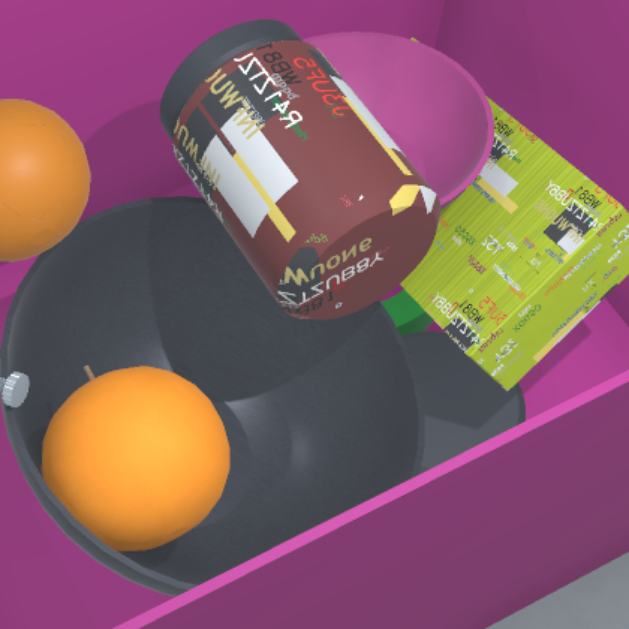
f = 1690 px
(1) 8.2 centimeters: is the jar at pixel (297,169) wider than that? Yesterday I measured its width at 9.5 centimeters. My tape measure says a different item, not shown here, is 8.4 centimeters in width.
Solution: yes
